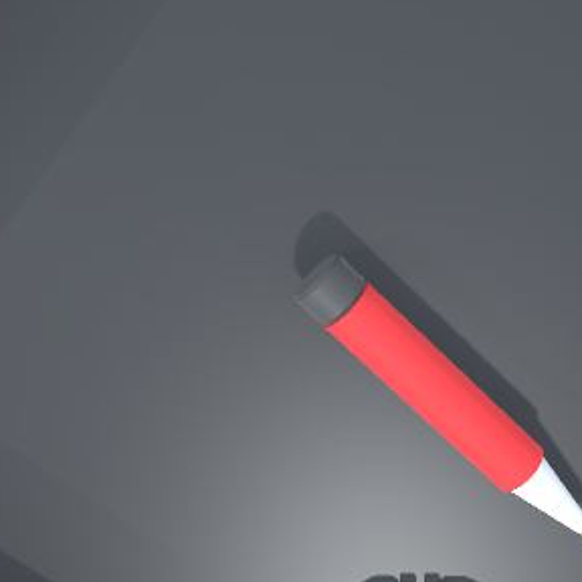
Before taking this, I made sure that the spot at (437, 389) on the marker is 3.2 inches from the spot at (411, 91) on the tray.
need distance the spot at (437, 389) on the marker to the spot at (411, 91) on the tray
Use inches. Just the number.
3.2
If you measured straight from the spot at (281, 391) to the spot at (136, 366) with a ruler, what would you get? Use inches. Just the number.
1.7
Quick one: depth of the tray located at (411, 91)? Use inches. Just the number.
10.2
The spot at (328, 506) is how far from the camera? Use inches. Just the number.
11.8
